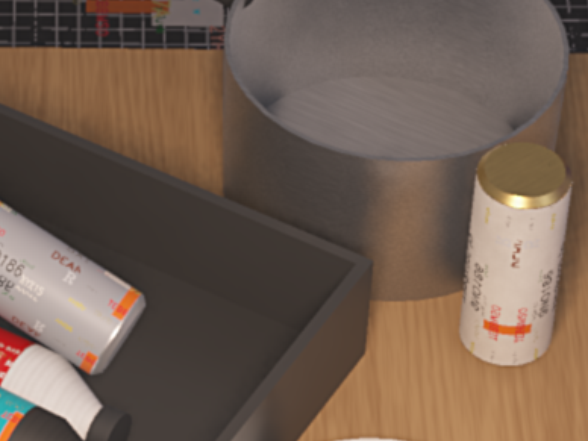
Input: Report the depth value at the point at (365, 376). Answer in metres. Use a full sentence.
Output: The camera is separated from the point at (365, 376) by 2.4 meters.
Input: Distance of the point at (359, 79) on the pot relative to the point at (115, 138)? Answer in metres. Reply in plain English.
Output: Straight-line distance, the point at (359, 79) on the pot to the point at (115, 138): 0.16 meters.
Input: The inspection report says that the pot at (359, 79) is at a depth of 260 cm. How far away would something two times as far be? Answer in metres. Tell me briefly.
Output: Going by the figure you gave, it's 5.2 meters.
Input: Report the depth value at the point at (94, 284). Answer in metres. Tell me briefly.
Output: The depth of the point at (94, 284) is 2.33 meters.
